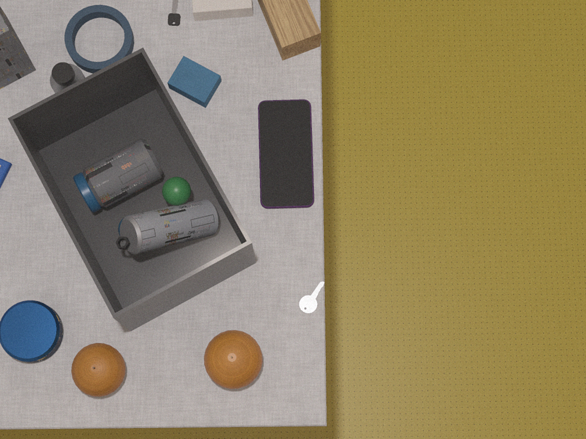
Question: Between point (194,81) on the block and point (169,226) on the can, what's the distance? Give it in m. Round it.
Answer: 0.2

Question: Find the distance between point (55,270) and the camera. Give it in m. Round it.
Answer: 1.7

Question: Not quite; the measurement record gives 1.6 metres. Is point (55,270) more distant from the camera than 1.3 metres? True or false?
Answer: True.

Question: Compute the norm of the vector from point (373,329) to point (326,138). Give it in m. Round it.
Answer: 0.4

